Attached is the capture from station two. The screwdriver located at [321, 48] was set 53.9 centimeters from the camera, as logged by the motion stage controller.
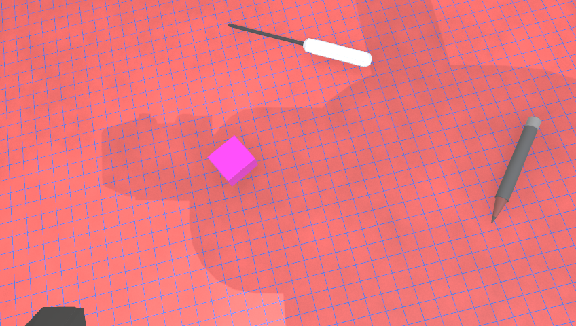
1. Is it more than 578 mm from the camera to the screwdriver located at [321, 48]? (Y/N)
N
